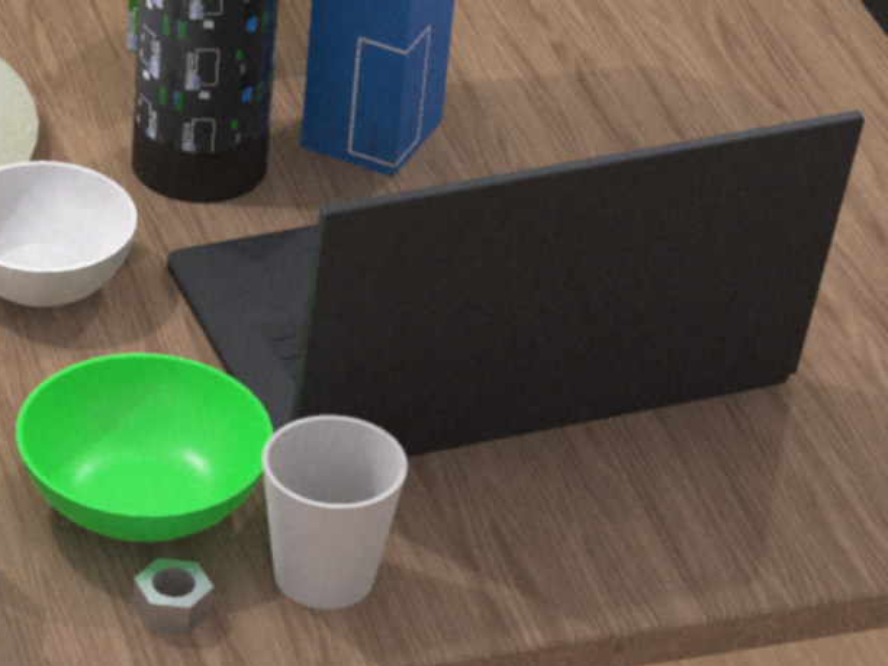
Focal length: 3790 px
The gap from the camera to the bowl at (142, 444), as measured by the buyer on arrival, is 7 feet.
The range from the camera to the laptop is 7 feet.
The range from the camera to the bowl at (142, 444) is 7 feet.
